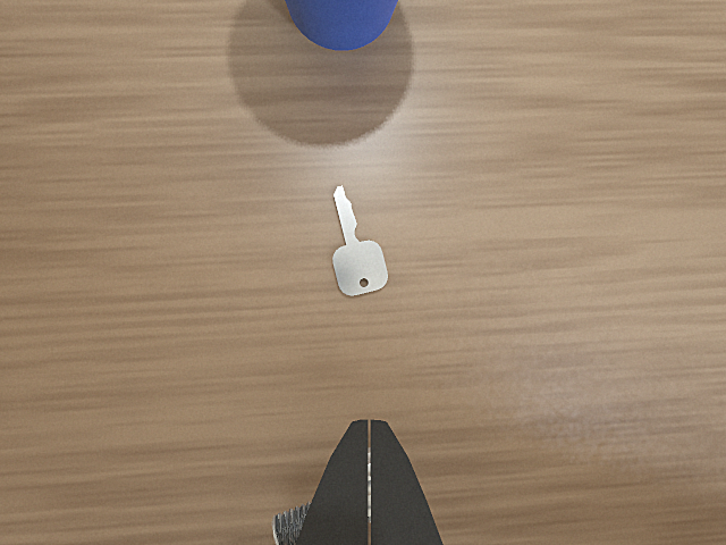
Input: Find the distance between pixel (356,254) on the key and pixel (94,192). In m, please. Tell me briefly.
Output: 0.12 meters or so.
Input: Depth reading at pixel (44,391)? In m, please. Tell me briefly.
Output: Maybe 0.202 meters.
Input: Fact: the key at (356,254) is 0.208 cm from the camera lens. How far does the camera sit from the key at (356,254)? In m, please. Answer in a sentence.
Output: That 0.208 cm doesn't fit this picture. I'd estimate 0.208 meters.
